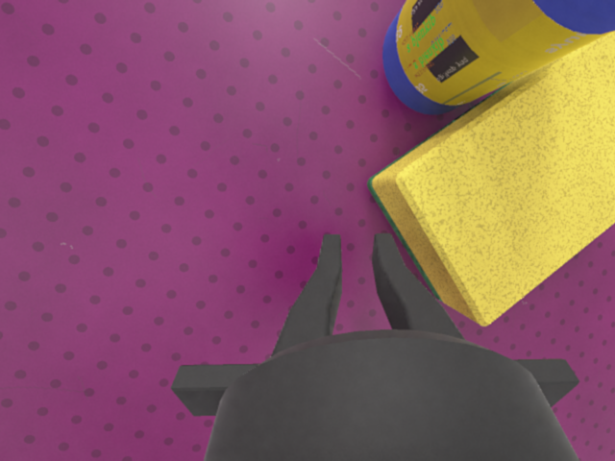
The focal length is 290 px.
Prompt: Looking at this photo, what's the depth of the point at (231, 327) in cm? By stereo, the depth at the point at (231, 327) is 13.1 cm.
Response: 13.1 cm.

